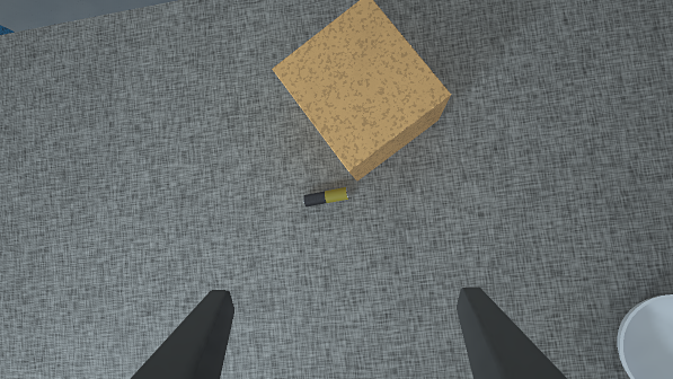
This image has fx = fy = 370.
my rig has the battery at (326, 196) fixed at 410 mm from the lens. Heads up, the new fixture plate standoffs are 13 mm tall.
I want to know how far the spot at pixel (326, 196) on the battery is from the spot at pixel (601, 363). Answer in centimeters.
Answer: The segment joining the spot at pixel (326, 196) on the battery and the spot at pixel (601, 363) has a length of 33.2 centimeters.
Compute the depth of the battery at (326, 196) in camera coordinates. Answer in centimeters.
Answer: The battery at (326, 196) sits 41 centimeters from the camera.
